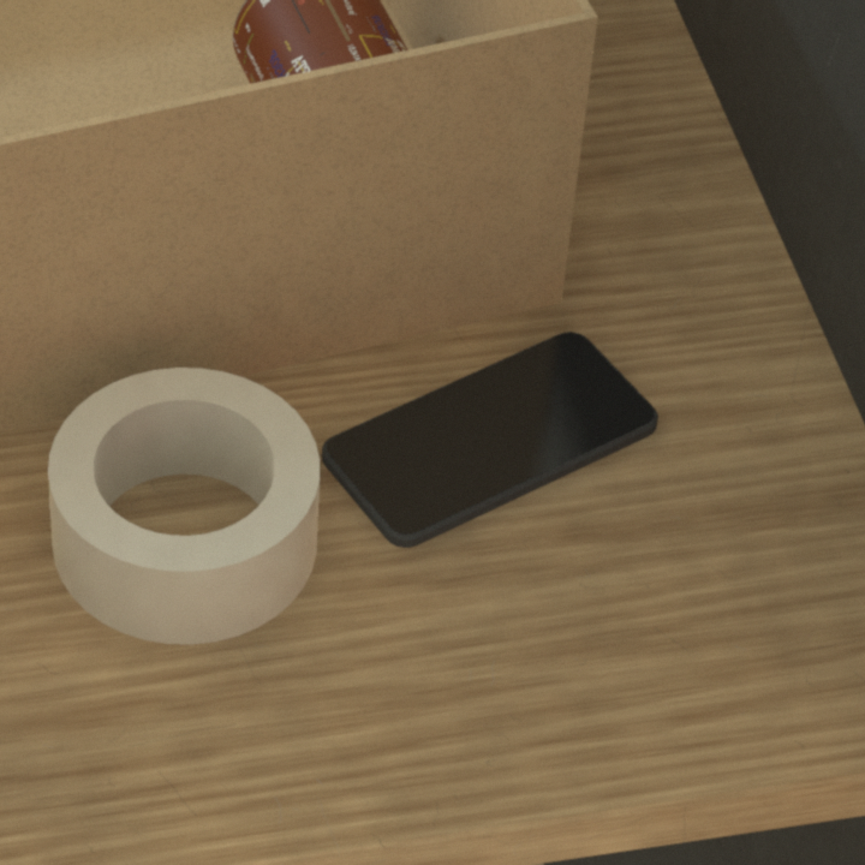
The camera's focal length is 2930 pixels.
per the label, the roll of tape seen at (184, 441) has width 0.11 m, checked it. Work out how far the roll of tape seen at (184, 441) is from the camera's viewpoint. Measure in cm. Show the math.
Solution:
Real size = 11.0 cm (as stated)
Edge pixels: (51, 505), (317, 505)
Apparent size = 317 - 51 = 266 px
Depth = focal length * real size / apparent size = 2930 * 11.0 / 266 = 121.2 cm
